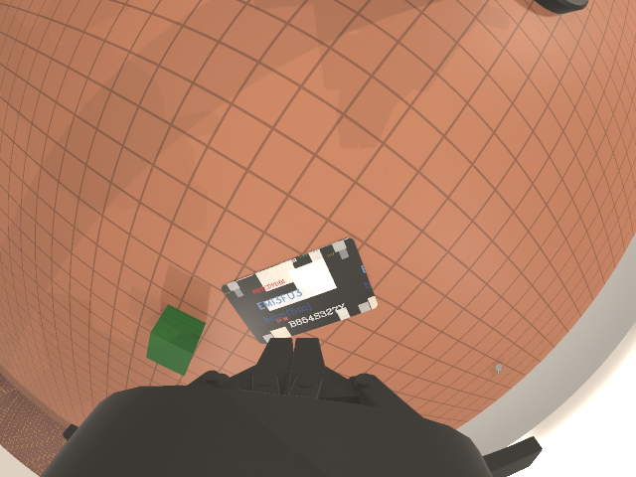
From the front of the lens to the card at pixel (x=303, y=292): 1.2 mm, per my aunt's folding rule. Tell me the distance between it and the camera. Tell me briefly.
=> 1.2 mm can't be right. It looks like about 161 mm.
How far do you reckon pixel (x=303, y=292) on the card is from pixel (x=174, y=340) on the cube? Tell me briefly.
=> Approximately 88 mm.
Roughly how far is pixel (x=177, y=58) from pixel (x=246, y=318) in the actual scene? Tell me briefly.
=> That's roughly 161 mm.
